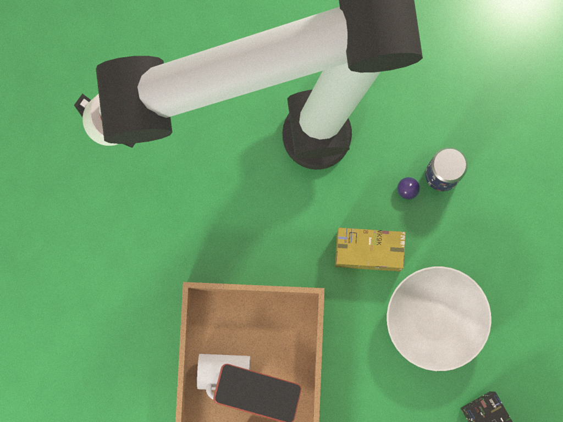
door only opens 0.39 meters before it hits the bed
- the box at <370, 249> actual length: 0.13 meters
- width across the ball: 0.04 meters
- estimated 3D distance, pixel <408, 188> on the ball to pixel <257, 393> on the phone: 0.48 meters
